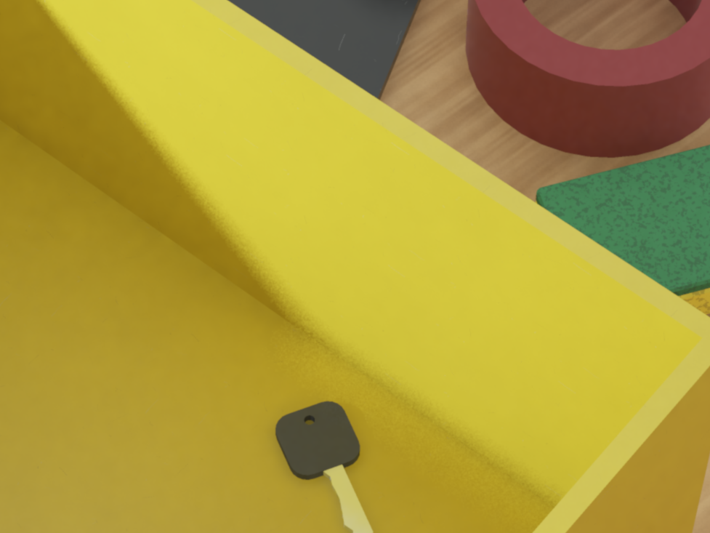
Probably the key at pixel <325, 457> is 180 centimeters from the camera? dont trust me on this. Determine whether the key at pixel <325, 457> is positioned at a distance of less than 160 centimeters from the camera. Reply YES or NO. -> YES.
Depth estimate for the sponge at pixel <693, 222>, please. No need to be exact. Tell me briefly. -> Seen from the camera, the sponge at pixel <693, 222> lies at a depth of 109 centimeters.
